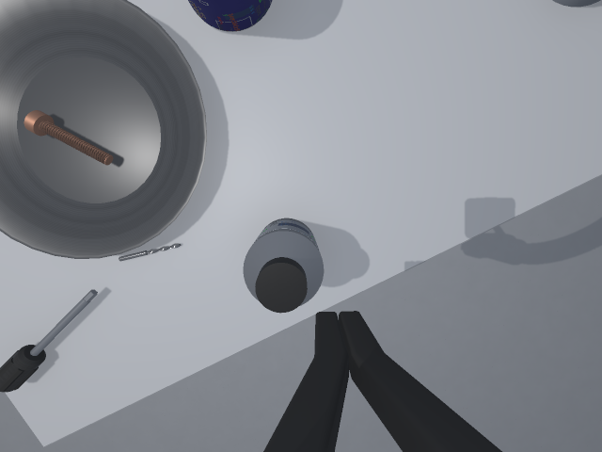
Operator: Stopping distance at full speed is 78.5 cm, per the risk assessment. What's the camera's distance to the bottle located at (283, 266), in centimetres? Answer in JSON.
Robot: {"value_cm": 17.2}
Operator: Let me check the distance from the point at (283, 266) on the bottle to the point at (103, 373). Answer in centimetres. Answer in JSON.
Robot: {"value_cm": 25.6}
